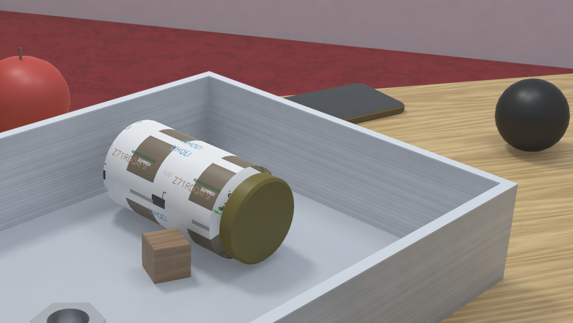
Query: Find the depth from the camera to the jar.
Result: 69.8 centimetres
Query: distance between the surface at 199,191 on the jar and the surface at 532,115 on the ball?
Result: 34.7 centimetres
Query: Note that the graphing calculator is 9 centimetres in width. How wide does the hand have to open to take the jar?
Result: 6.4 centimetres
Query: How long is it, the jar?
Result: 14.6 centimetres
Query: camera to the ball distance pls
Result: 89.9 centimetres
